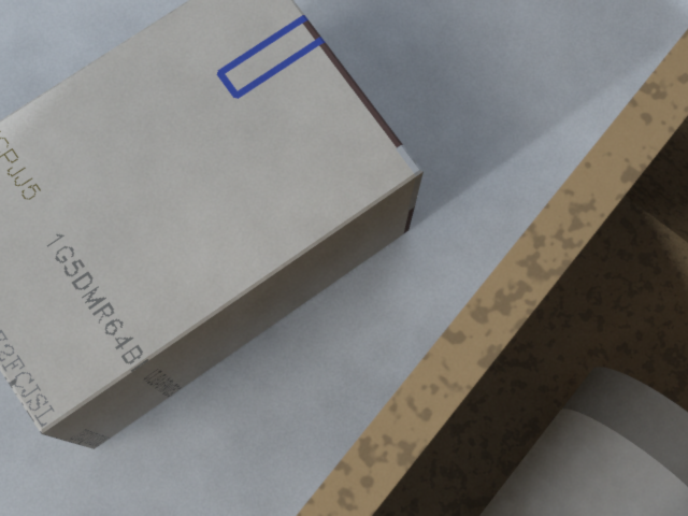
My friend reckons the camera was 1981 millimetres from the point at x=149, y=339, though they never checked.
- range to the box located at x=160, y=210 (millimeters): 290
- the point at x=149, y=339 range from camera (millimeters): 283
